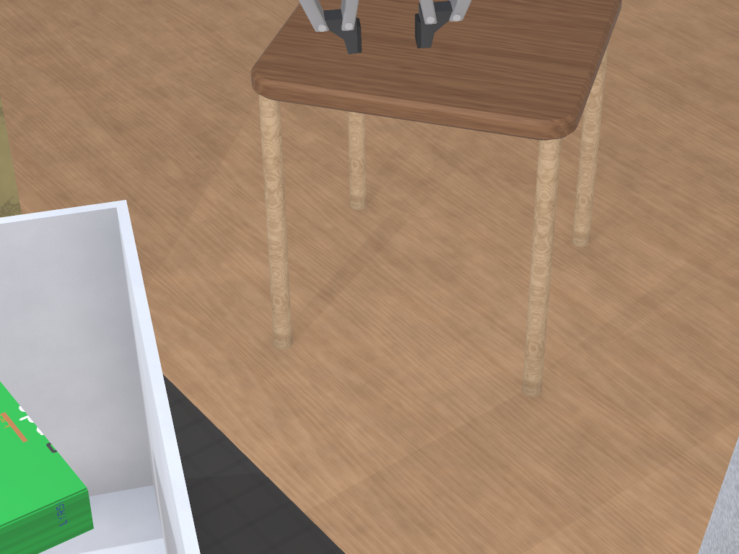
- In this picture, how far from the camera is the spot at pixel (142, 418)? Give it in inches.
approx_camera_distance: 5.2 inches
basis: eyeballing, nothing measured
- 37.2 inches
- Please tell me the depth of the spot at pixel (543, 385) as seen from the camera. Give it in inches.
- 86.6 inches
